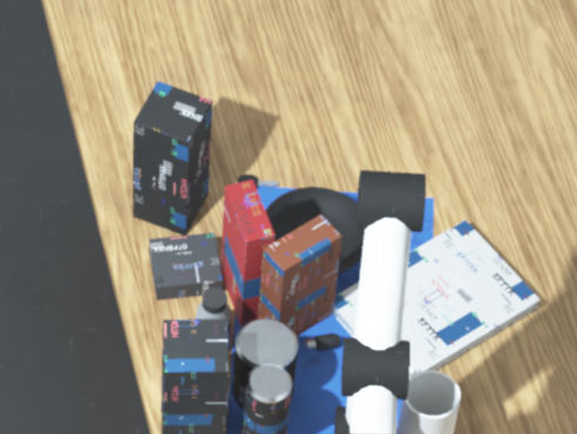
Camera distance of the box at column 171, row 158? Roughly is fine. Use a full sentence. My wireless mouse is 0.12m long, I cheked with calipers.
The range from the camera to the box at column 171, row 158 is 3.1m.

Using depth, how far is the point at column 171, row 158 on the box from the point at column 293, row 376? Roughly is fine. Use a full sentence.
A string stretched from the point at column 171, row 158 on the box to the point at column 293, row 376 would measure 0.3m.

